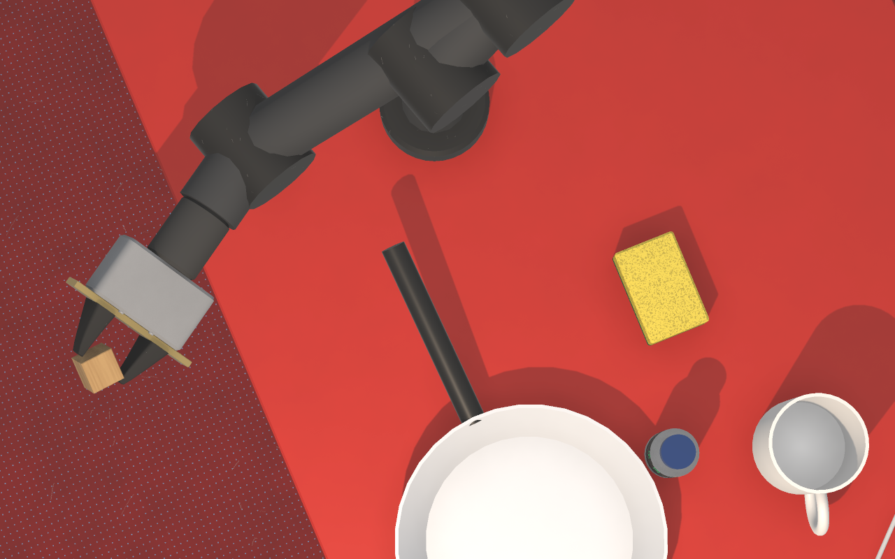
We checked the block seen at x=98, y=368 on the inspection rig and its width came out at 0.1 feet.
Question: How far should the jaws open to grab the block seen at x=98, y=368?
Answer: 0.1 feet

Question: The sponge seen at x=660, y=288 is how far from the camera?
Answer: 5.7 feet

